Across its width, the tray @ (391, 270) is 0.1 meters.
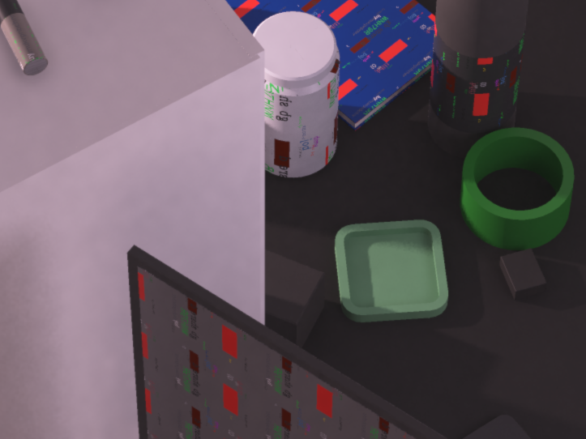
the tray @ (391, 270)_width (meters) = 0.1
